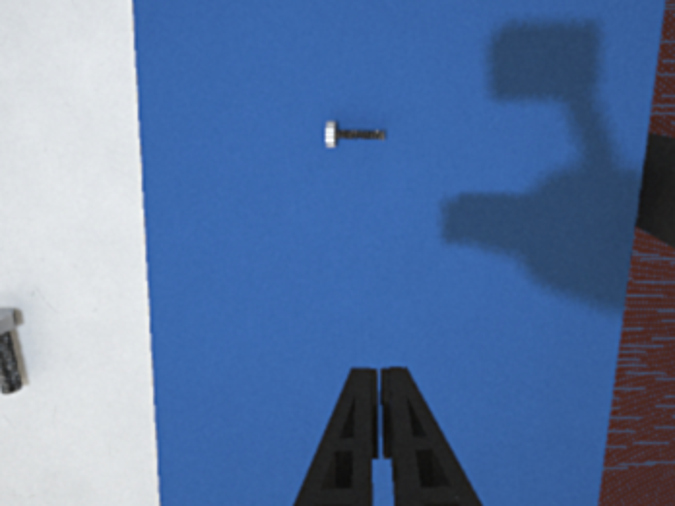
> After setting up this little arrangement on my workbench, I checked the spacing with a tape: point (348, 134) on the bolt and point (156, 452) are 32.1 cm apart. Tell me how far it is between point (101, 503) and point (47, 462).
around 5.9 cm
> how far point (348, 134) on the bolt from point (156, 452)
32.1 cm
